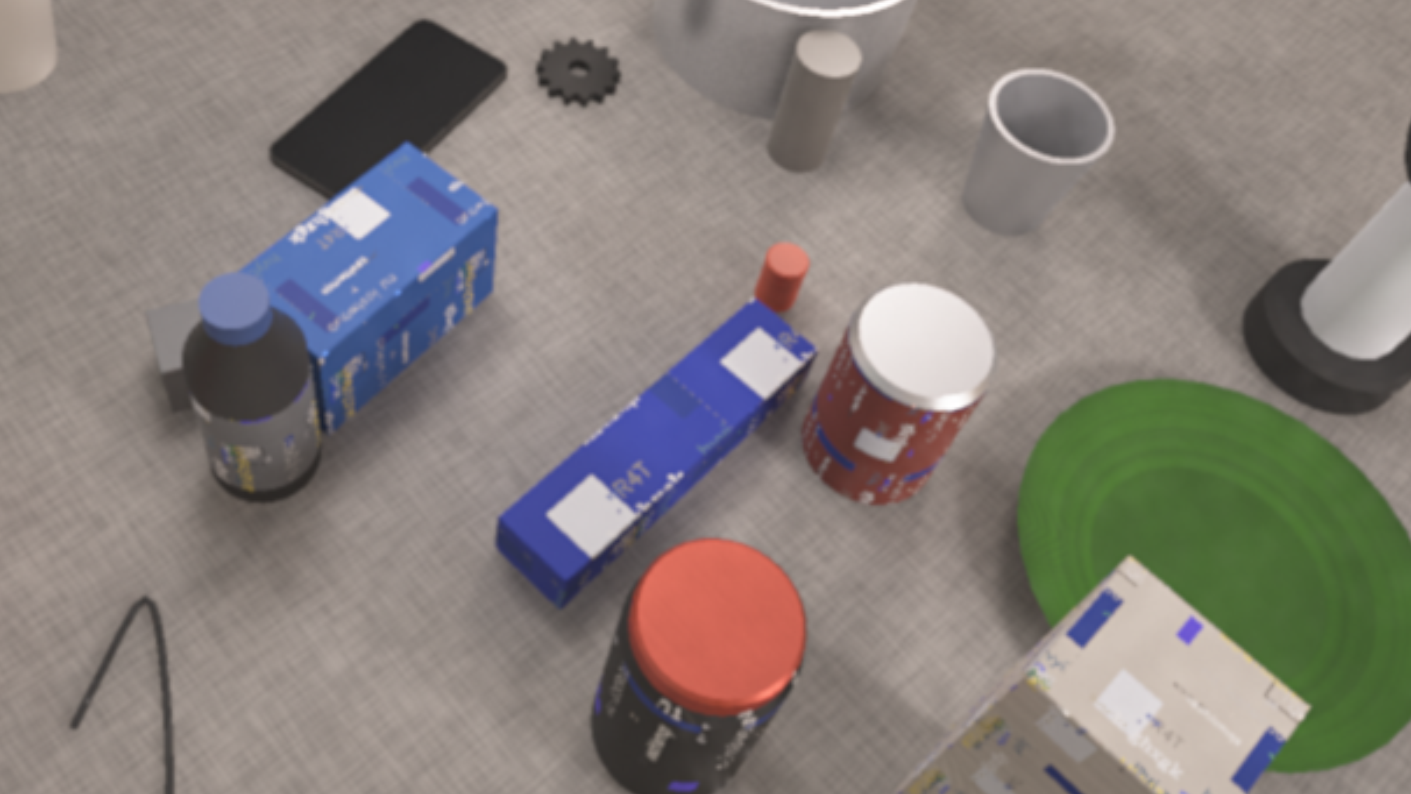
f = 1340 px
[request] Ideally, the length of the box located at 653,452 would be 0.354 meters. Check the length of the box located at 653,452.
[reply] 0.202 meters
